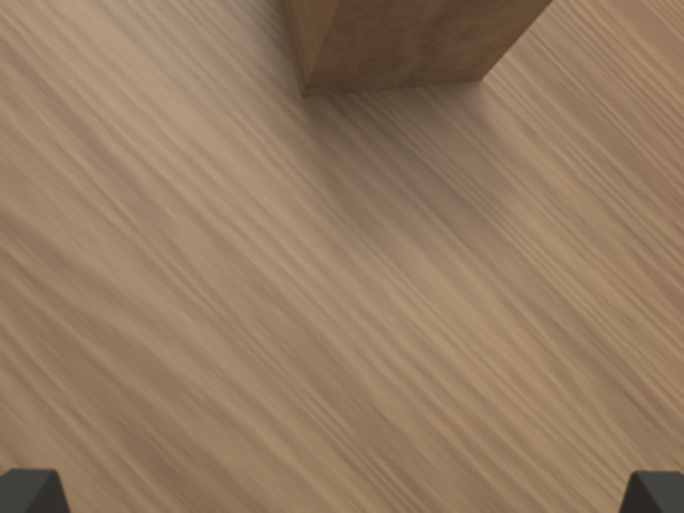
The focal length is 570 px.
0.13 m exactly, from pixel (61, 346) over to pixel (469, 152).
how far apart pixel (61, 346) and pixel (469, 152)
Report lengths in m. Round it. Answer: 0.13 m
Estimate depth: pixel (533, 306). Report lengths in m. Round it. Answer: 0.18 m
